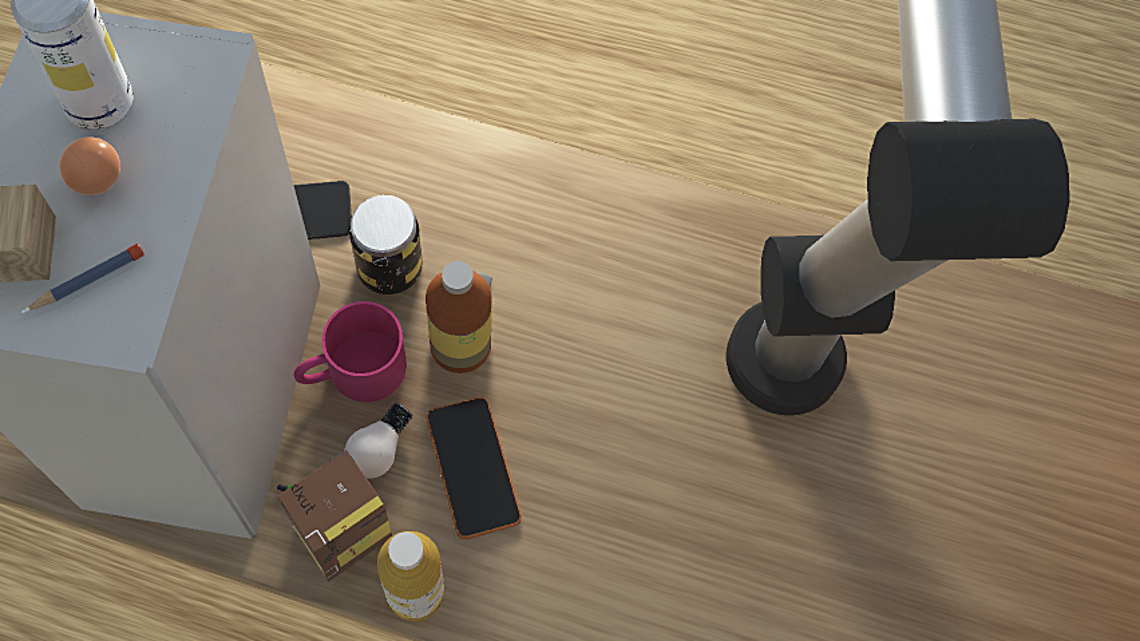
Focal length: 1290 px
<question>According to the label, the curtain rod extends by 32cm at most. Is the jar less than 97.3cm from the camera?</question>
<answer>Nope.</answer>
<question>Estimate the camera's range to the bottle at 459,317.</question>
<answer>Approx. 127.3cm.</answer>
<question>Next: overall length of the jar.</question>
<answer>Approx. 11.3cm.</answer>
